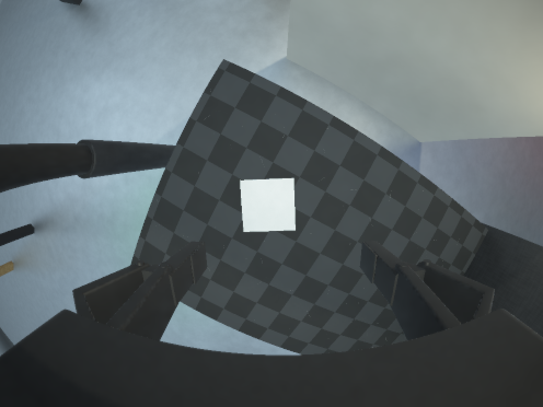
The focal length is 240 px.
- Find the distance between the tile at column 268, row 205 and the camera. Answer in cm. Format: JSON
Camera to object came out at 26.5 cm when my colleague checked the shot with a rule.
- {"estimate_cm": 26.5}
